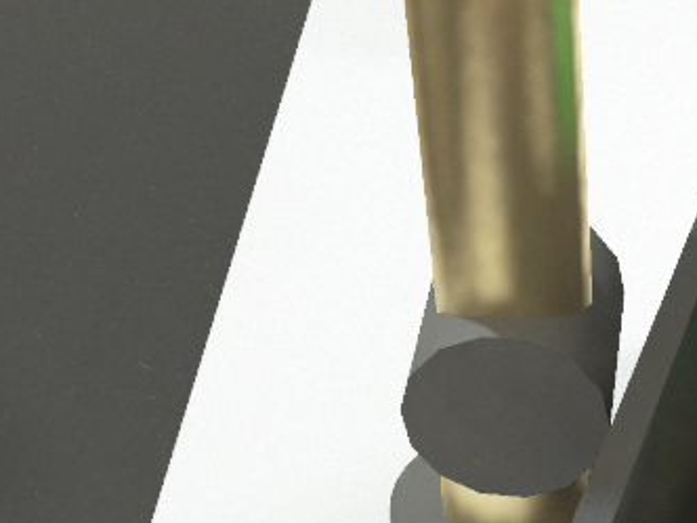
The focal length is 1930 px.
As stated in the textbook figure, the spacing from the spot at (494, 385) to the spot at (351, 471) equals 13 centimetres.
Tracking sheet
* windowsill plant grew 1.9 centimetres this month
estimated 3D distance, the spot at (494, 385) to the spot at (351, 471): 13 centimetres
